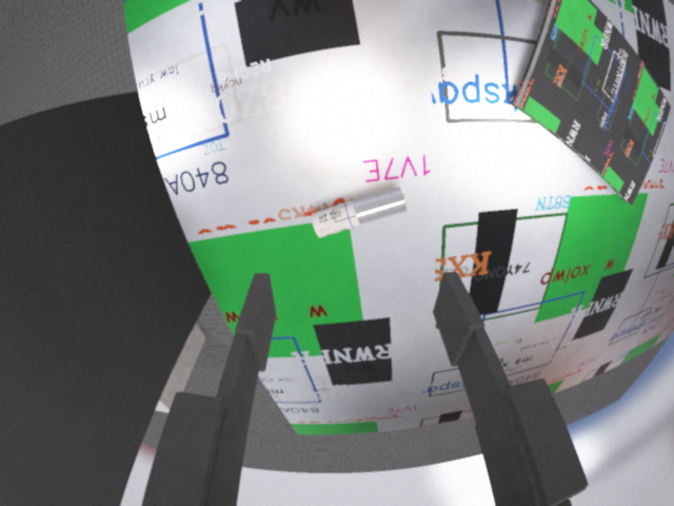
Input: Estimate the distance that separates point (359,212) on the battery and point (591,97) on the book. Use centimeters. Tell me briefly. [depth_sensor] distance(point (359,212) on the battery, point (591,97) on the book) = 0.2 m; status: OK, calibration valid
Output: Straight line: 20 cm.
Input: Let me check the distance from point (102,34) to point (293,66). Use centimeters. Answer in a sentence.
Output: It comes to 142.2 cm.
